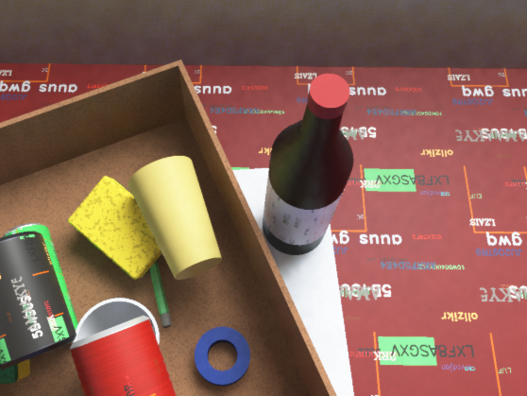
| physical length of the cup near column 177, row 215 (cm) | 12.4 |
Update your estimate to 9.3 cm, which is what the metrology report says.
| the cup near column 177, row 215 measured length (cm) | 9.3 |
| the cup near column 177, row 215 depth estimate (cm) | 46 |
